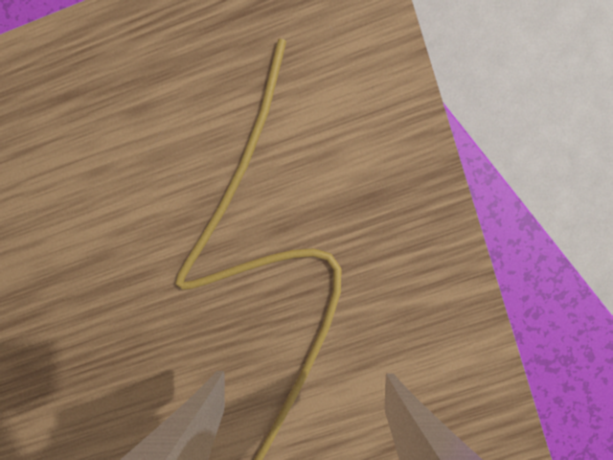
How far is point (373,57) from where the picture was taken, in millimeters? Depth: 201 mm.
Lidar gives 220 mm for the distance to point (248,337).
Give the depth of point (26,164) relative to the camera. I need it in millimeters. That's 212 mm.
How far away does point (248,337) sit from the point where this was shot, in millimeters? I'll go with the given 220 mm.
